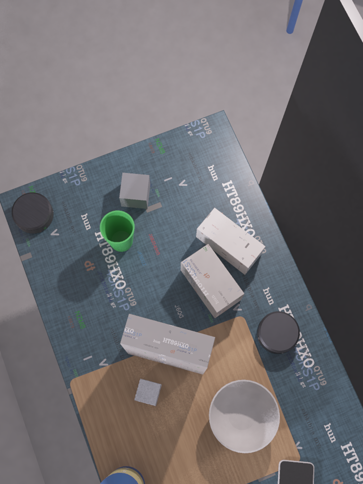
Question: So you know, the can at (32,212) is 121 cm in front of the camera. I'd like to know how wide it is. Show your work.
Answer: Distance = 121.0 cm (your figure)
Edges: (16, 223), (49, 201)
Apparent span = √((49 − 16)² + (223 − 201)²) = 40 px
Focal length ≈ 650 px
Physical span = distance × apparent span / focal length = 121.0 × 40 / 650 = 7.4 cm
